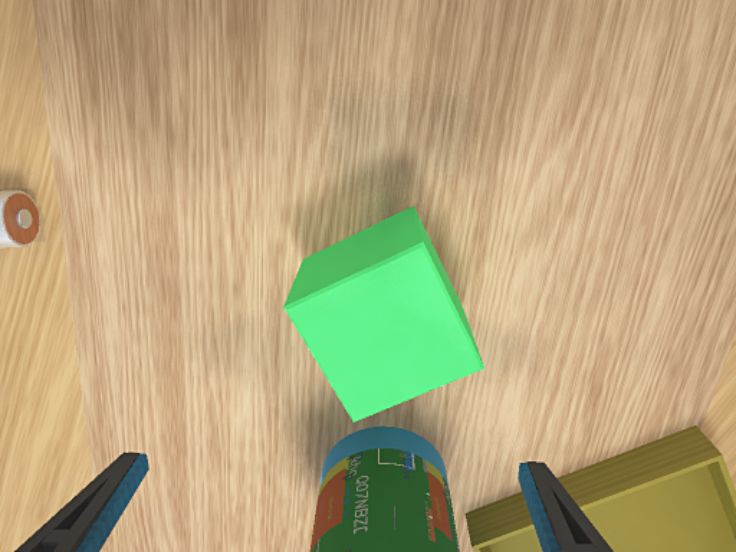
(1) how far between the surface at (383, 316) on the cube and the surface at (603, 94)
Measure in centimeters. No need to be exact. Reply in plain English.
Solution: The vector from the surface at (383, 316) on the cube to the surface at (603, 94) has a length of 11 cm.
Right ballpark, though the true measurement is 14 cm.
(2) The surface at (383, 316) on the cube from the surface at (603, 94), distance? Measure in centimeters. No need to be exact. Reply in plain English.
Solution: A string stretched from the surface at (383, 316) on the cube to the surface at (603, 94) would measure 14 cm.
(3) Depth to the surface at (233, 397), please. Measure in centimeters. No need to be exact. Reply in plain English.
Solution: The z-distance from the camera to the surface at (233, 397) is 29 cm.
